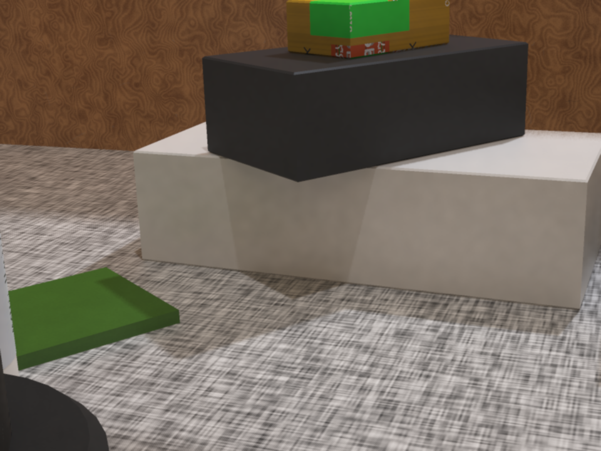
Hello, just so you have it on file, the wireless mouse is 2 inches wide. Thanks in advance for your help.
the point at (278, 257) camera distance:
16.1 inches
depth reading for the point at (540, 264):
14.4 inches
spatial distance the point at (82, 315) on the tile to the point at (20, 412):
5.4 inches
